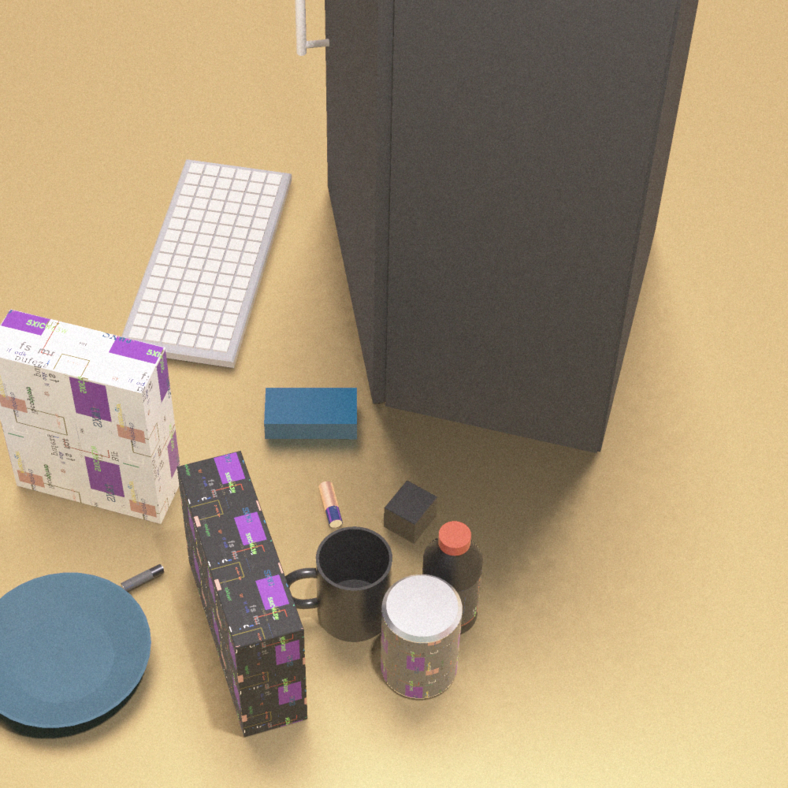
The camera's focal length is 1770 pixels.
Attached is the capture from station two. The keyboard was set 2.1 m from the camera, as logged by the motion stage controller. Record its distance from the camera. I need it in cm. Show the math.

Depth = 210.0 cm (your figure)
No estimate is needed, so the answer is 210.0 cm.
